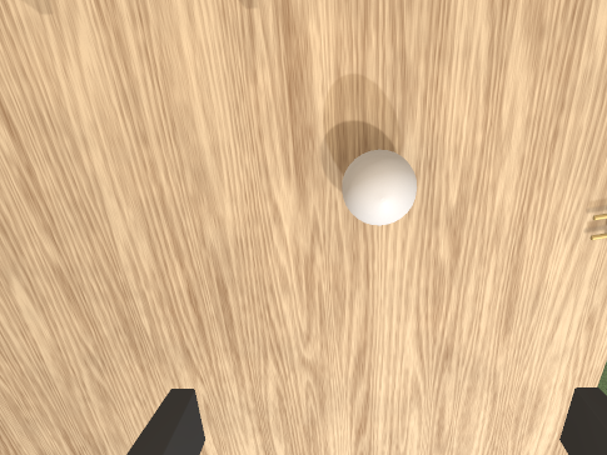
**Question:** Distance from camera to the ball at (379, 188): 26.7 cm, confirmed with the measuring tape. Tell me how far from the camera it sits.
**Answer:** Using the given value, 26.7 cm.

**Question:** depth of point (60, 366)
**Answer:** The depth is 42.8 cm.

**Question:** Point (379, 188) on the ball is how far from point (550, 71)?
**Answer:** Straight line: 15.7 cm.

